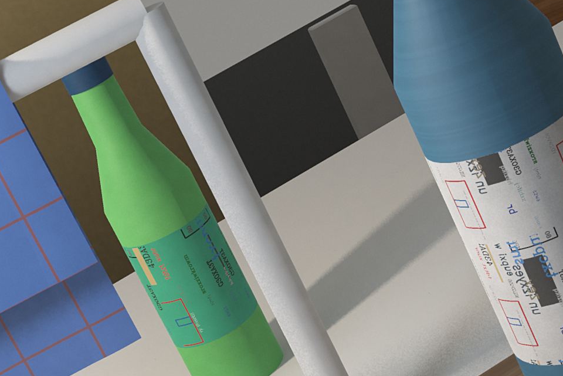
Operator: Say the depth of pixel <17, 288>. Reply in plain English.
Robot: Looks like 66.5cm.
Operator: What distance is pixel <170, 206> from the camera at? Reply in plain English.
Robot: It's about 85.2cm away.
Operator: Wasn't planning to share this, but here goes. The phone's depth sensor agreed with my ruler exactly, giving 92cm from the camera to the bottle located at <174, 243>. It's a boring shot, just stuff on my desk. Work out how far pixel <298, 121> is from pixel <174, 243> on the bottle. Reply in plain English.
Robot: I get 347.3cm.
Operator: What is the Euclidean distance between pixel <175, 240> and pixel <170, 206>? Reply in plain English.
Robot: I get 2.3cm.
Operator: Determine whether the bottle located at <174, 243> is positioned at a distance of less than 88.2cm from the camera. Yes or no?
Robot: no
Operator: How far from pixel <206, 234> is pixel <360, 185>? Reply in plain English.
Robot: 33cm
